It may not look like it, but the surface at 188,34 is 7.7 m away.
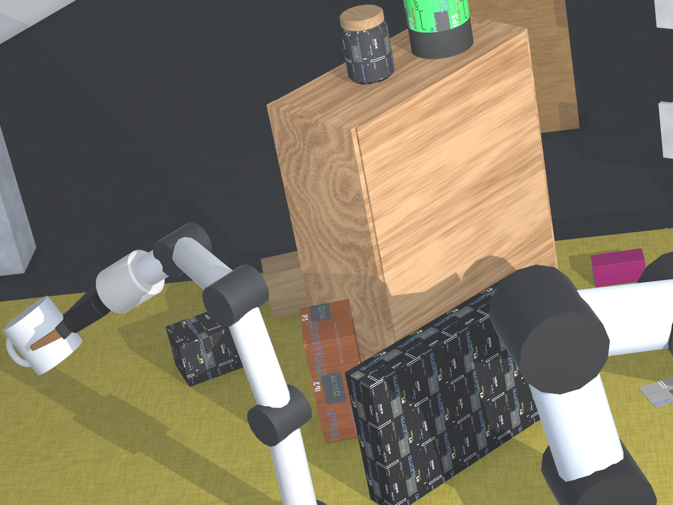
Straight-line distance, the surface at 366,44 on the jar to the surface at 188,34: 4.7 m.
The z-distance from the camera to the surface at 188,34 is 7.7 m.
